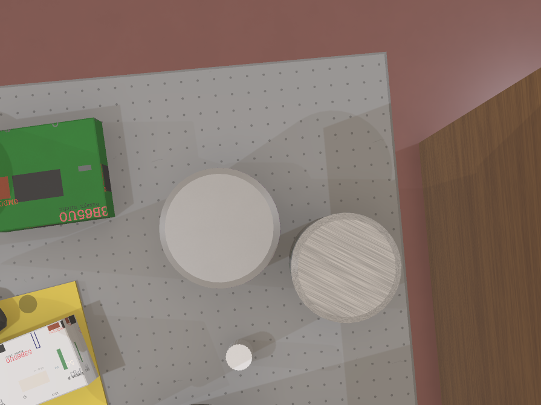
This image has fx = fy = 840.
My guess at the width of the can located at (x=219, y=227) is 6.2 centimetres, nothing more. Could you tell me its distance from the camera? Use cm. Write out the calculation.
Actual span ~ 7.3 cm
Endpoints: (159, 228), (280, 228)
Apparent span = 280 - 159 = 121 px
Distance from the camera = focal length * actual span / apparent span = 840 * 7.3 / 121 = 50.7 cm
